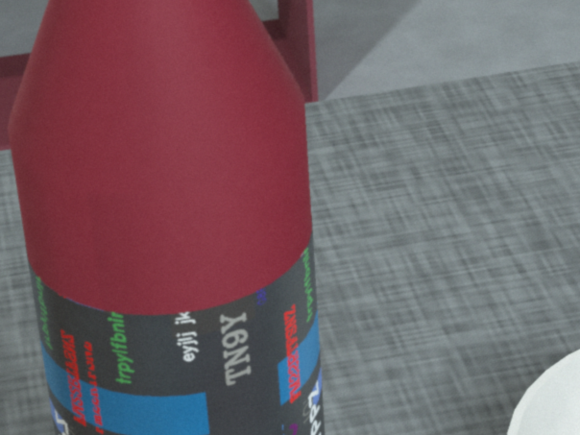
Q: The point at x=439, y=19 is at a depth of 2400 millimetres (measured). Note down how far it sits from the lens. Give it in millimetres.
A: 2400 millimetres
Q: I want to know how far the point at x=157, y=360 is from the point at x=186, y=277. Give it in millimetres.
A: 25 millimetres
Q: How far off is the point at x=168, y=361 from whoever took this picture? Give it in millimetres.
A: 472 millimetres
